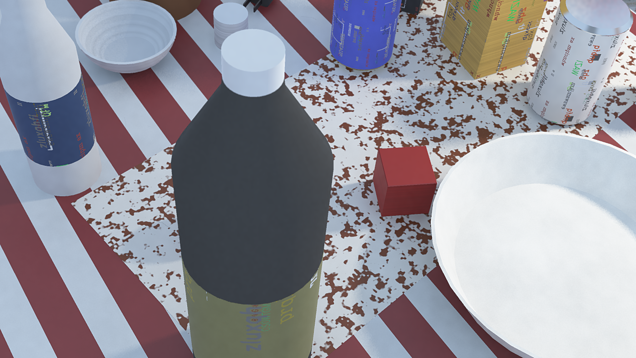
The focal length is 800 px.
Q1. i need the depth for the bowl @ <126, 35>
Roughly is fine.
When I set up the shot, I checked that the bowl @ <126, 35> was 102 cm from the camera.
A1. 102 cm.

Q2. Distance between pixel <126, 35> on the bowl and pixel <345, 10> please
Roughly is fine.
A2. About 29 cm.

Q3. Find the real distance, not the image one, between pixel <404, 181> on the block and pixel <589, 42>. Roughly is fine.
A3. About 26 cm.

